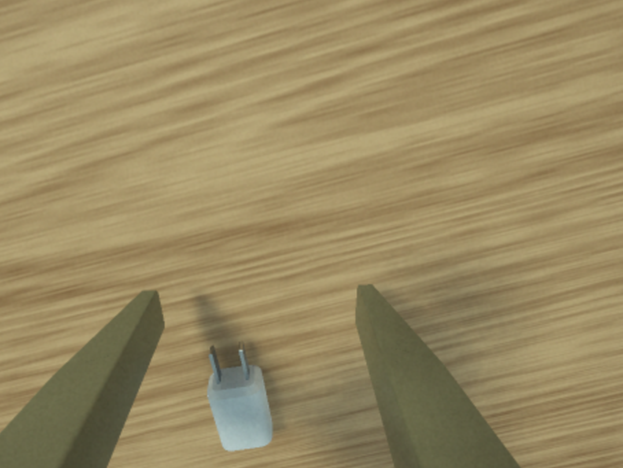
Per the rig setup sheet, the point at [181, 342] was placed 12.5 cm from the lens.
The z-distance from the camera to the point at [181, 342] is 12.5 cm.
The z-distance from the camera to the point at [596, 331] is 14.1 cm.
